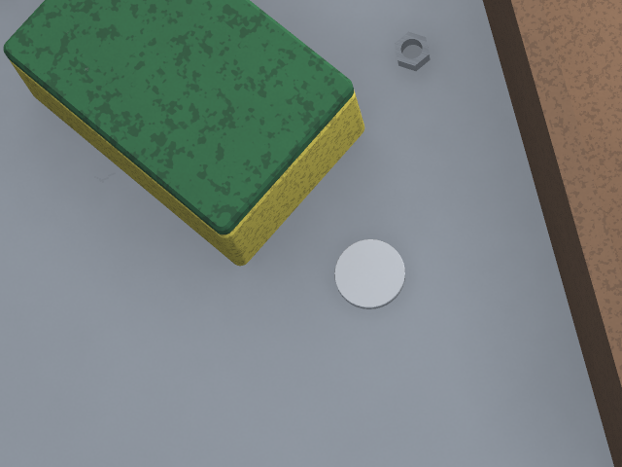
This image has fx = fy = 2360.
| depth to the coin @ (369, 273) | 692 millimeters. |
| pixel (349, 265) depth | 694 millimeters. |
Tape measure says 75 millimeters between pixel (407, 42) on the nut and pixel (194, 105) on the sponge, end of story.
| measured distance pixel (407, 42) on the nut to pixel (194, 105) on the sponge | 75 millimeters. |
